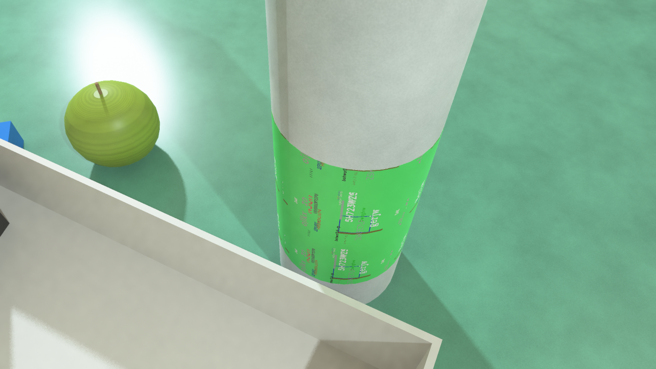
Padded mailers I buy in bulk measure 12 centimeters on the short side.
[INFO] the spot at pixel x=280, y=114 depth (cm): 22
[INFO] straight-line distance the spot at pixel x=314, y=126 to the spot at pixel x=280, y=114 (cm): 2
